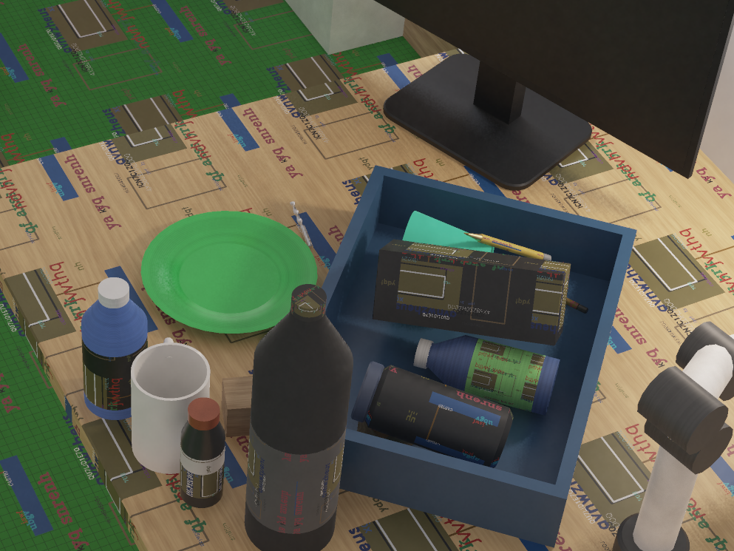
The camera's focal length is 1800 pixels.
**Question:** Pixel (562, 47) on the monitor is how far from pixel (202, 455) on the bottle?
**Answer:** 2.2 feet

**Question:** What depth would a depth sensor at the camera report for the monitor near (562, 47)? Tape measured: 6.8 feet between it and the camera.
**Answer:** 6.8 feet

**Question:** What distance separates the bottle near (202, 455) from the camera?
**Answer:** 5.6 feet

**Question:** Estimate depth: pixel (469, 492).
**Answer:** 5.7 feet

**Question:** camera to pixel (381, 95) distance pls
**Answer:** 7.4 feet

